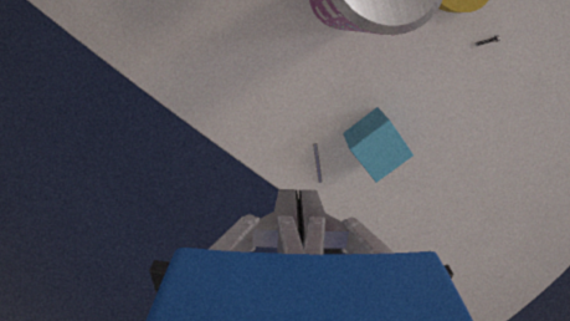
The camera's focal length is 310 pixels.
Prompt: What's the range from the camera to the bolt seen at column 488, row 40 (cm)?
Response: 22.2 centimetres

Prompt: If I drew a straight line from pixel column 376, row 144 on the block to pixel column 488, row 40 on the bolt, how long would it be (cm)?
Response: 14.6 centimetres

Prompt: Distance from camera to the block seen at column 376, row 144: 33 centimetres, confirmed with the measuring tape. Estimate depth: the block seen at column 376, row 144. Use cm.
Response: 33 centimetres

